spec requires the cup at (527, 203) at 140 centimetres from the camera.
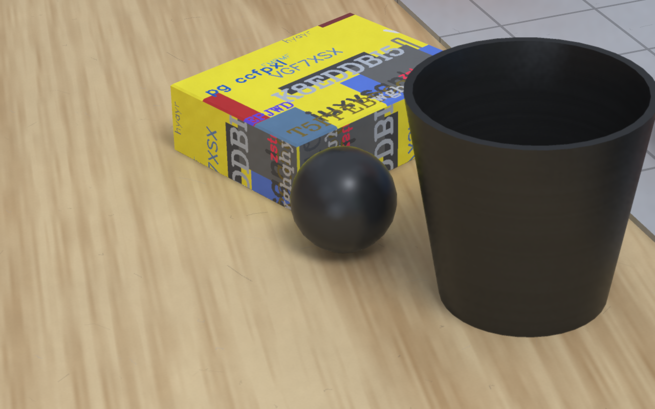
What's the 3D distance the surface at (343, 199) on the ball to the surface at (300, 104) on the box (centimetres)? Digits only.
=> 7.5
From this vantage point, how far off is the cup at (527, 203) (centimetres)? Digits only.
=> 58.6
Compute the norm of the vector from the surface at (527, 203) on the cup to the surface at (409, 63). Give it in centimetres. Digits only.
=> 16.7
